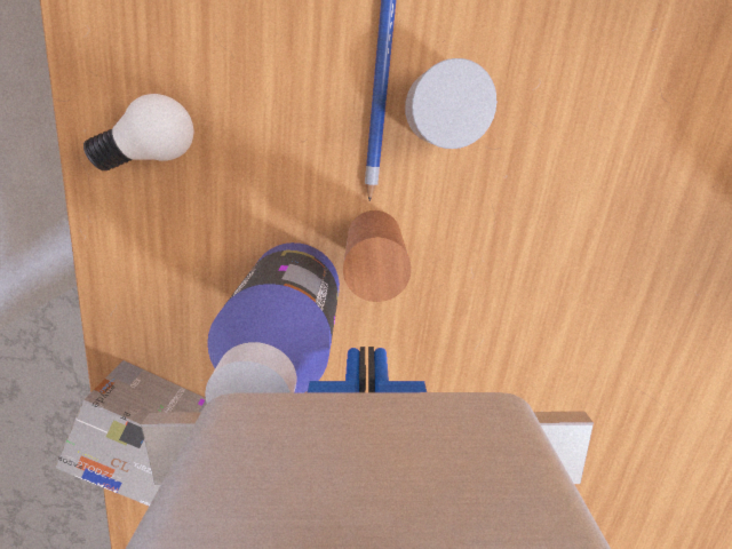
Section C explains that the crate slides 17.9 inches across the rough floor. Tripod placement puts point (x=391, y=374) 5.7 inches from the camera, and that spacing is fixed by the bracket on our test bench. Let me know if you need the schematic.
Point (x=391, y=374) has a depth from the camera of 5.7 inches.
